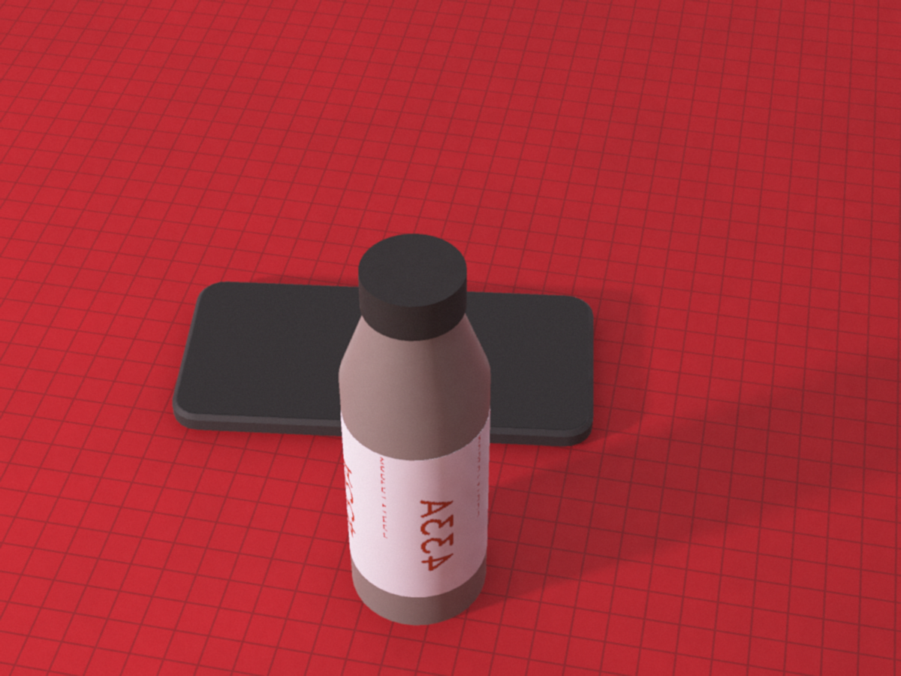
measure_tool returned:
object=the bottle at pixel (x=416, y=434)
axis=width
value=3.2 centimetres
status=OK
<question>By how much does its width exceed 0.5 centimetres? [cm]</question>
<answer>2.7</answer>
